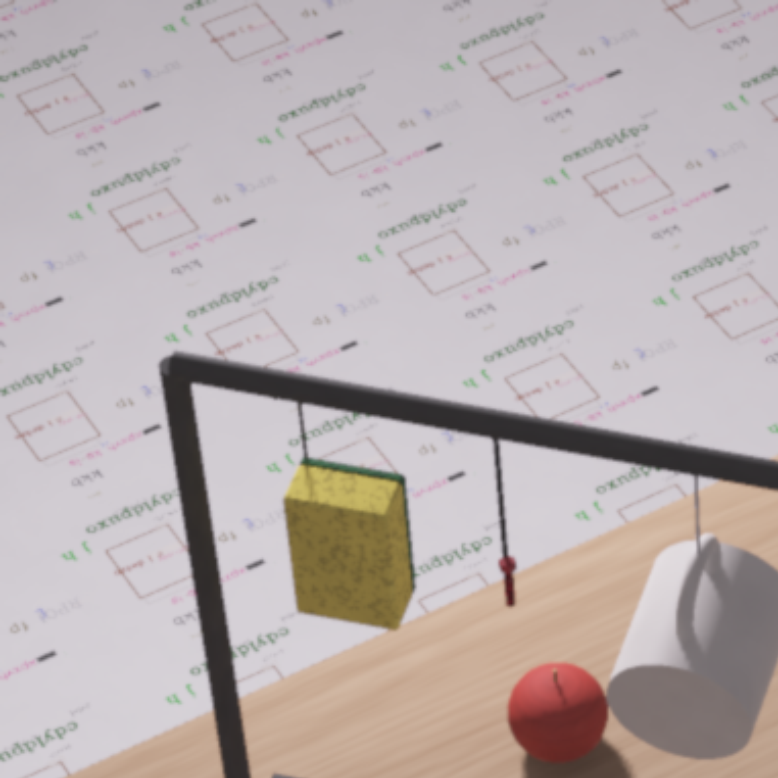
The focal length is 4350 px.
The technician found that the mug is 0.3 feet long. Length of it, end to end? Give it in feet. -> 0.3 feet.
